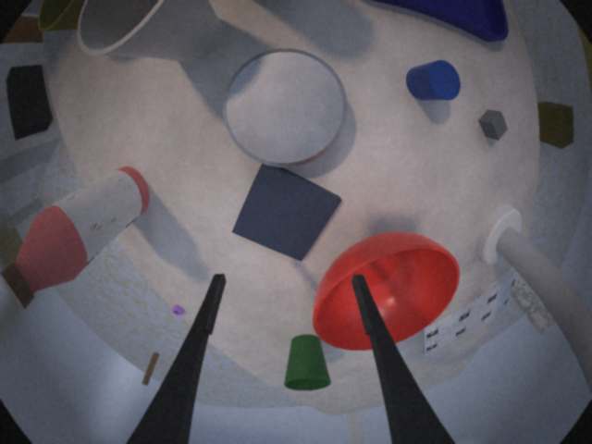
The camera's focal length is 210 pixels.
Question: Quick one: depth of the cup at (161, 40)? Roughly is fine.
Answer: 7 cm

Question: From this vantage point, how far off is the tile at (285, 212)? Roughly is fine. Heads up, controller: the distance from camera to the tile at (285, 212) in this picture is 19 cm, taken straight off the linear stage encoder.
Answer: 19 cm

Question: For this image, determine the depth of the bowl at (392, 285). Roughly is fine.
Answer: 24 cm

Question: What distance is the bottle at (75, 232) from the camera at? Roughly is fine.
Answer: 9 cm

